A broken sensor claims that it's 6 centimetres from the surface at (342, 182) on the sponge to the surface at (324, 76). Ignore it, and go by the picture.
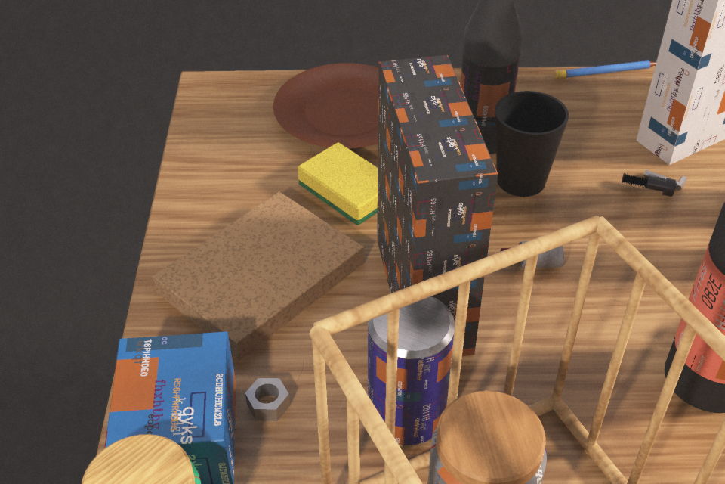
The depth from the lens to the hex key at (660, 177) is 98 centimetres.
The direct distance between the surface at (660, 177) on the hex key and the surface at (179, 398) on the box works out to 57 centimetres.
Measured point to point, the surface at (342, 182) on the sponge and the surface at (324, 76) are 22 centimetres apart.
